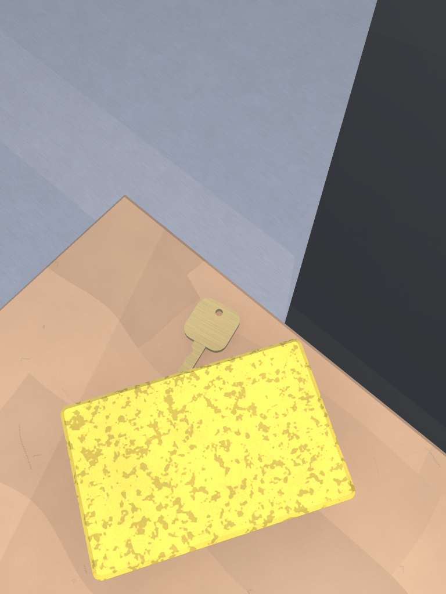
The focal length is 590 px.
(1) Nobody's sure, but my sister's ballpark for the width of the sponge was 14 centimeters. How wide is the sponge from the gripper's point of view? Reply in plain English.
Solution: For the sponge, the width is 7.3 centimeters.
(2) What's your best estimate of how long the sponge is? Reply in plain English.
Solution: The true length of the sponge, not its pixel size, is 11.3 centimeters.
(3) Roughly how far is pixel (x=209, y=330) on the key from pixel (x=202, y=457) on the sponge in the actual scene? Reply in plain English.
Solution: In the real scene, pixel (x=209, y=330) on the key and pixel (x=202, y=457) on the sponge are separated by 7.6 centimeters, point to point.
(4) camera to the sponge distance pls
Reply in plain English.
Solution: Along the camera's viewing axis, the sponge is 25.5 centimeters out.
